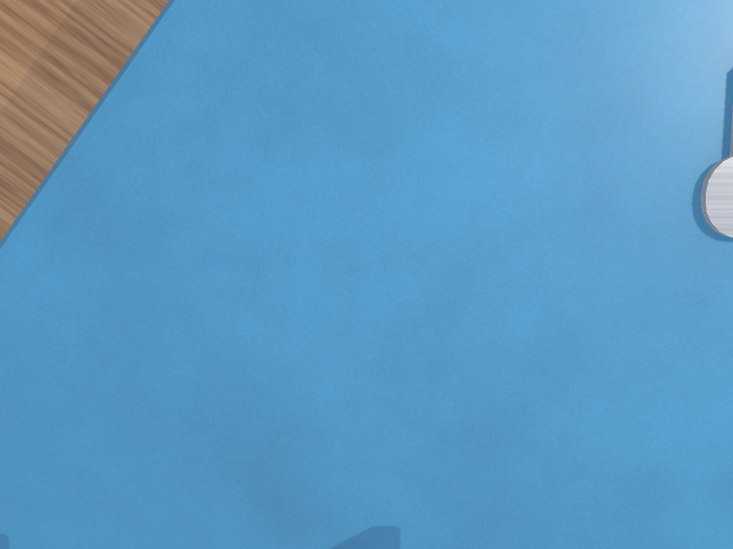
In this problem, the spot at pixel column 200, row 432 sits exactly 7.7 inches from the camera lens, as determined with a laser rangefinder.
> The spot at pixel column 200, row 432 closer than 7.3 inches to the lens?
No.
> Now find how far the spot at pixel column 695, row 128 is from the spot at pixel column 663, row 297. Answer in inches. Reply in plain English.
It comes to 1.9 inches.
